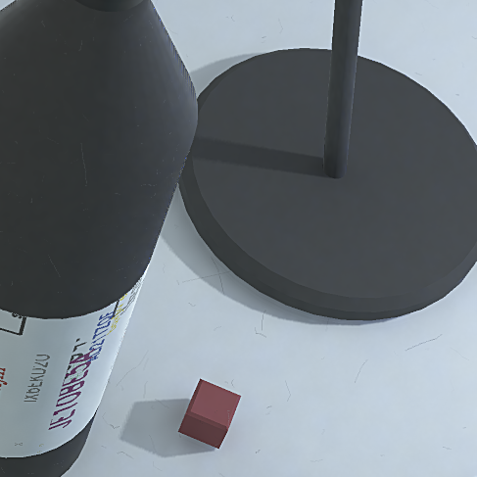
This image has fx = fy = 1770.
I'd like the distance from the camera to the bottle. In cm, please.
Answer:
60 cm
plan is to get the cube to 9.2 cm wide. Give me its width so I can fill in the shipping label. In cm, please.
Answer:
2 cm
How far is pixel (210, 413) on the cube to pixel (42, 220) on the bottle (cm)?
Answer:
22.6 cm
